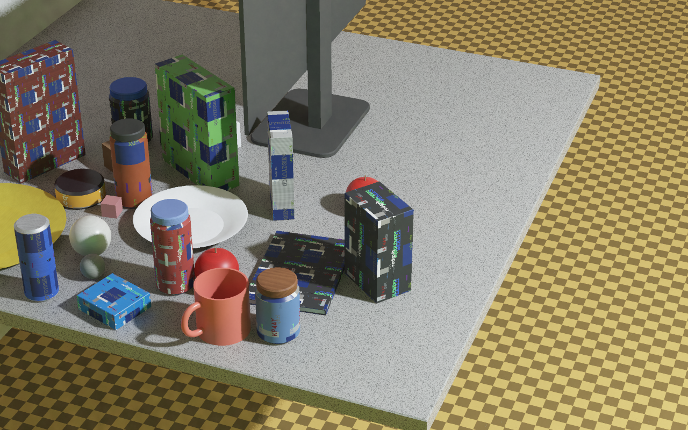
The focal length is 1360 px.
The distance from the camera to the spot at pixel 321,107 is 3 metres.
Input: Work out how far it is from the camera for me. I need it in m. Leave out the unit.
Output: 3
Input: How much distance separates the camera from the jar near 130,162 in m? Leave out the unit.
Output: 2.7
